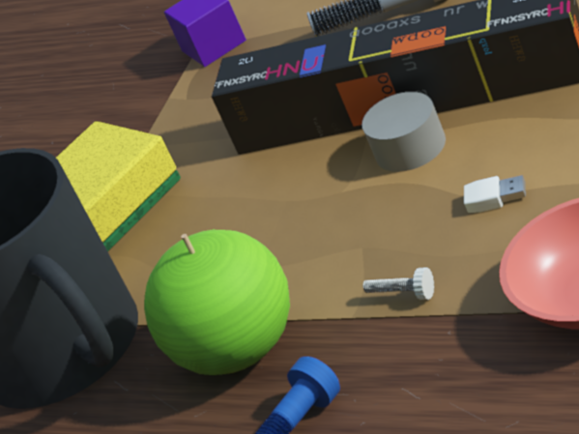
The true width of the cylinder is 37 millimetres.
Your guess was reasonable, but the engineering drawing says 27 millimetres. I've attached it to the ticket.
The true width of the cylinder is 27 millimetres.
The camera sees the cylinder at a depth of 654 millimetres.
